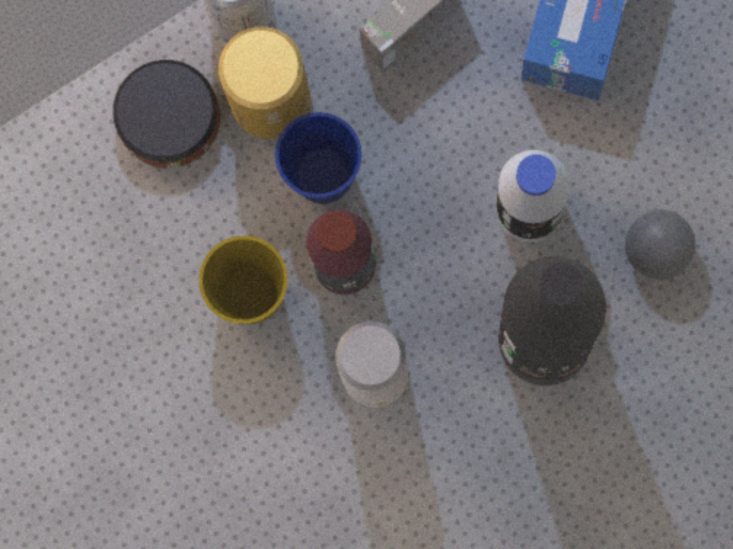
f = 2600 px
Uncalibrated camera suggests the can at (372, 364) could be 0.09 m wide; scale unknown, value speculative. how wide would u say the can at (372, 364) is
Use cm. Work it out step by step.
Depth: about 196.0 cm
Endpoints: (340, 375), (405, 353)
Apparent size = sqrt((405 - 340)^2 + (375 - 353)^2) = 69 px
Real size = depth * apparent size / focal length = 196.0 * 69 / 2600 = 5.2 cm
